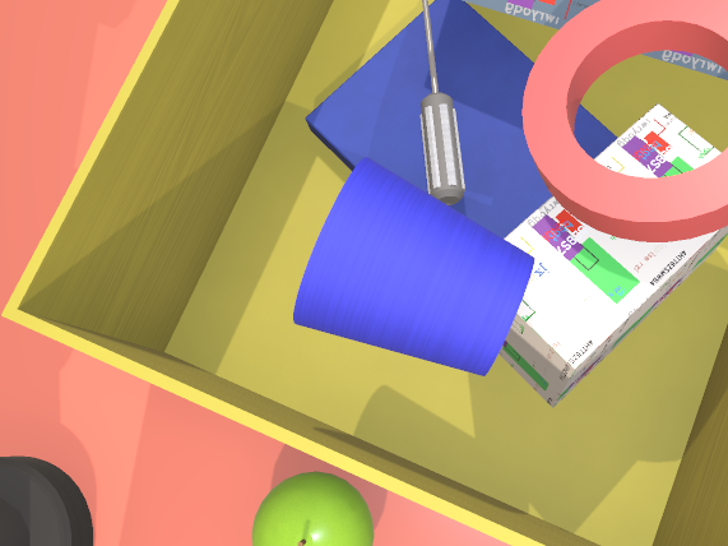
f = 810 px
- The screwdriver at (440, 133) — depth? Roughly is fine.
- 0.44 meters, roughly.
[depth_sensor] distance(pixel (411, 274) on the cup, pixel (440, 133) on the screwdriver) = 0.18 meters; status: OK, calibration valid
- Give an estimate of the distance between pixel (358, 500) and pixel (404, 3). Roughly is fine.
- 0.33 meters
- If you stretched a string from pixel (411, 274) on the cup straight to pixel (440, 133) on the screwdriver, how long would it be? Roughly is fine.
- It's 0.18 meters, as stated.
